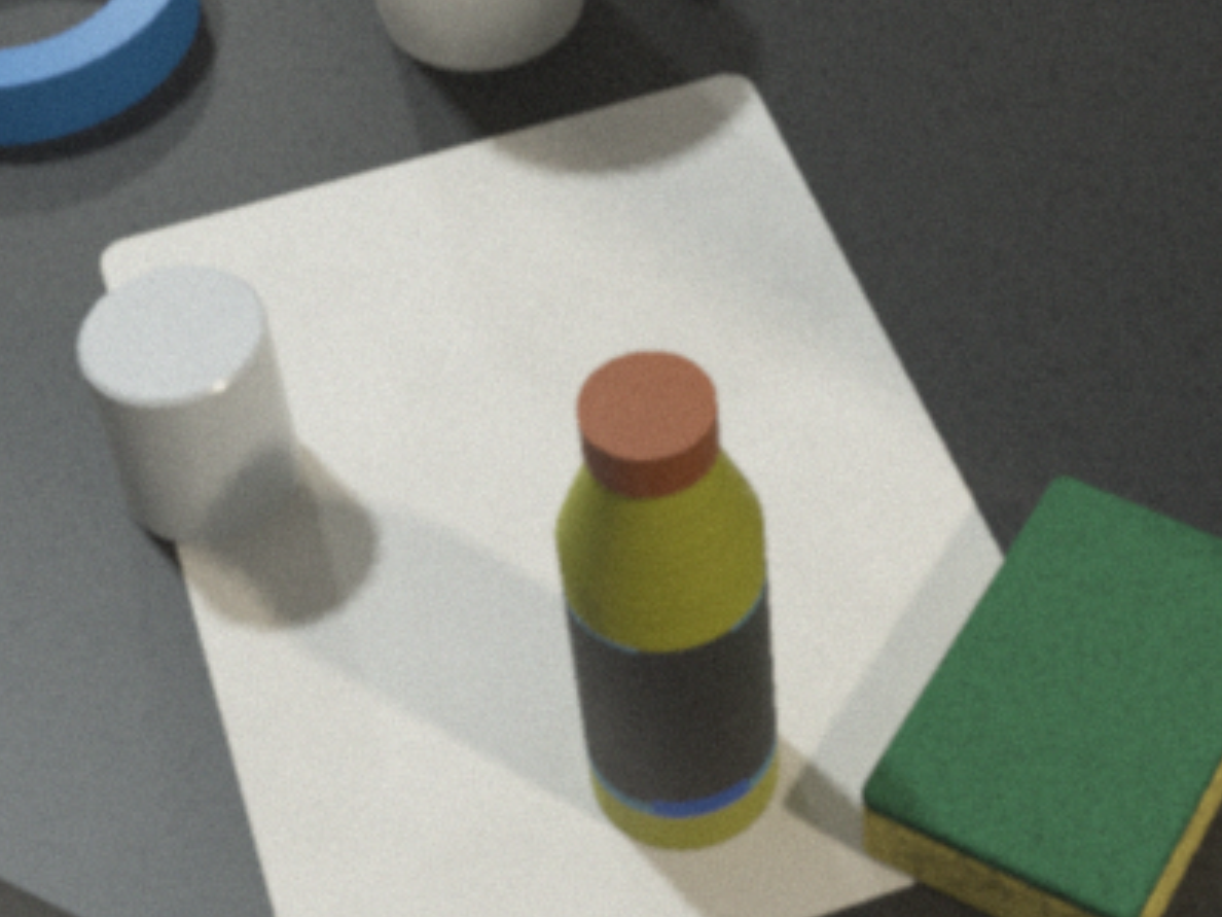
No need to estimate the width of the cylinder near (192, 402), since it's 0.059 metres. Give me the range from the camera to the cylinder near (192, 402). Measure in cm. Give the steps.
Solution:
Actual size = 5.9 cm (given)
Edges: (101, 432), (281, 376)
Size in the image = √((281 − 101)² + (432 − 376)²) = 189 px
Focal length ≈ 2780 px
Depth = focal length × actual size / size in the image = 2780 × 5.9 / 189 = 86.8 cm
